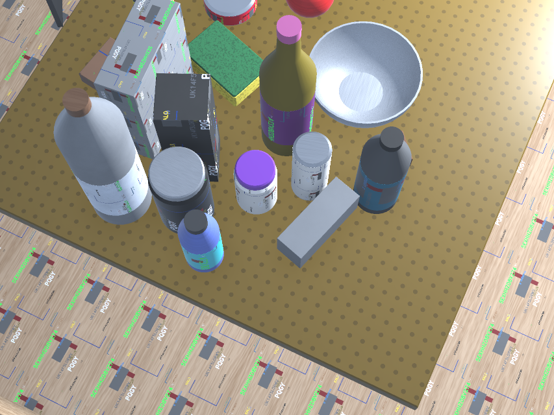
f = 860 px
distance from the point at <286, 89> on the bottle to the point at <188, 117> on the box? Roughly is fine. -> Estimated: 13 cm.
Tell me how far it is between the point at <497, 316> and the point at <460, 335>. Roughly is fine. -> About 10 cm, straight-line.
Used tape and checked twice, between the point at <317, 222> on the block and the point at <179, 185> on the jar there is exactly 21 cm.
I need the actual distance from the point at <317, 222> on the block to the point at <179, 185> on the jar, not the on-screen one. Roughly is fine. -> 21 cm
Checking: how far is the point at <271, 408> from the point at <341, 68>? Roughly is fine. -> 94 cm
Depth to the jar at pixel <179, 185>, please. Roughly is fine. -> The camera is 112 cm from the jar at pixel <179, 185>.
